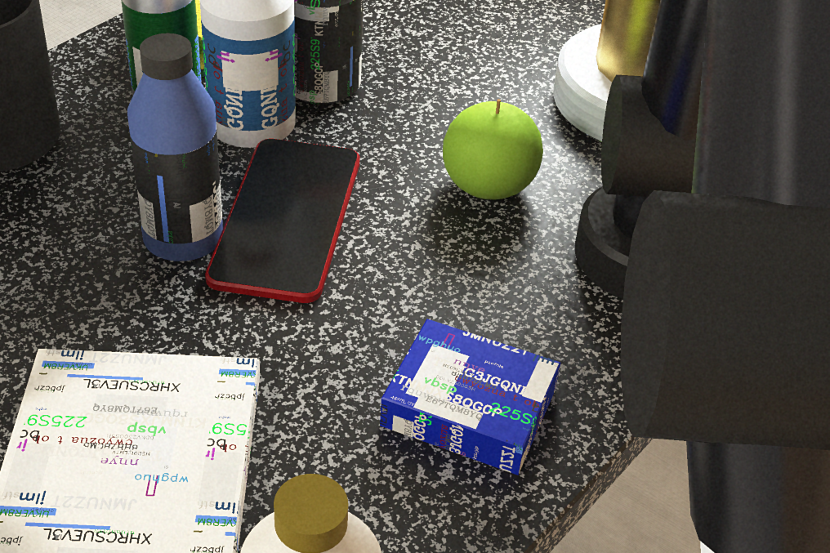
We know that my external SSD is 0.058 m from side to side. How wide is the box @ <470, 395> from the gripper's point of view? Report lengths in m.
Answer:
0.085 meters
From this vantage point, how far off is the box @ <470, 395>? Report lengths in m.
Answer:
0.685 meters
